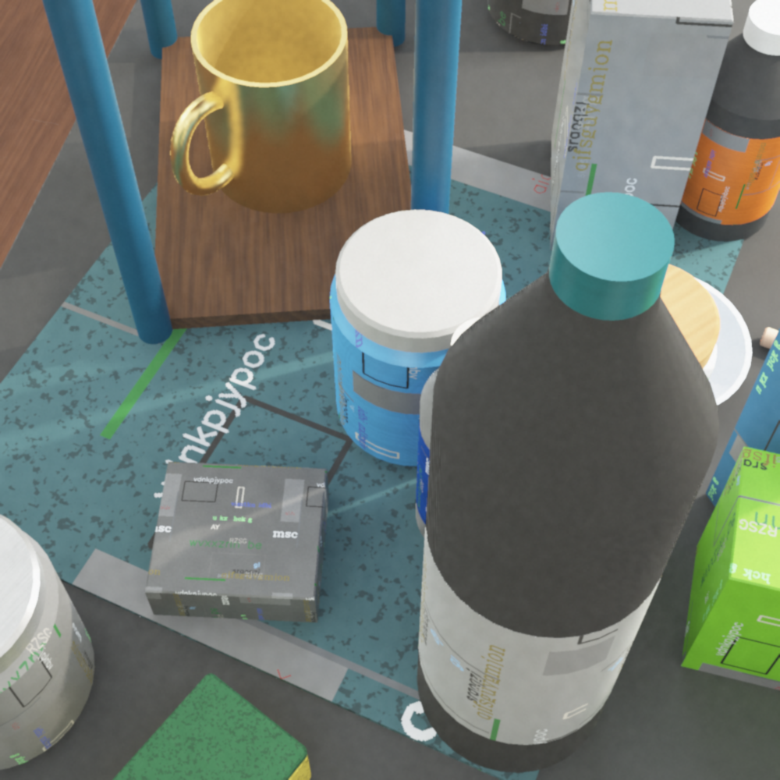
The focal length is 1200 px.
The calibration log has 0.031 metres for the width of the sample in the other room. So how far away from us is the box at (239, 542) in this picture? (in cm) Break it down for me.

True size ~ 8.1 cm
Opposite edges: (154, 537), (324, 545)
Size in the image = sqrt((324 - 154)**2 + (545 - 537)**2) = 170 px
Depth = focal length * true size / size in the image = 1200 * 8.1 / 170 = 57.2 cm
